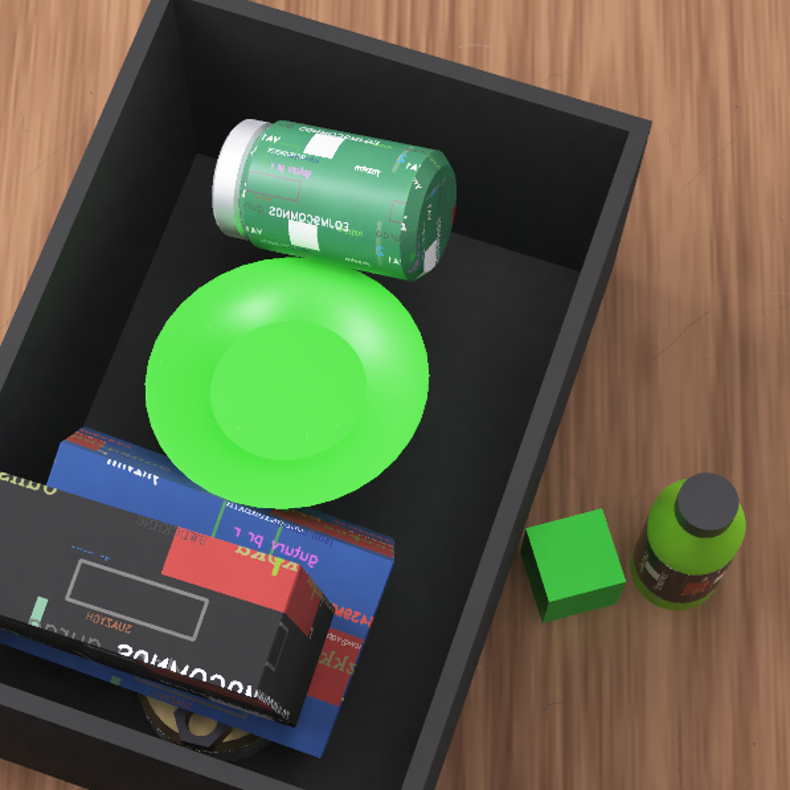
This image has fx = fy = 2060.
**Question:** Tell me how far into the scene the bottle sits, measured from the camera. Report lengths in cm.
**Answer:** 102.8

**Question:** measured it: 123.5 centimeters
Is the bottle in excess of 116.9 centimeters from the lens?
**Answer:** yes

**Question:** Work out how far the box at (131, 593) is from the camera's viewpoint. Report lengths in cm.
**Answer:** 107.9

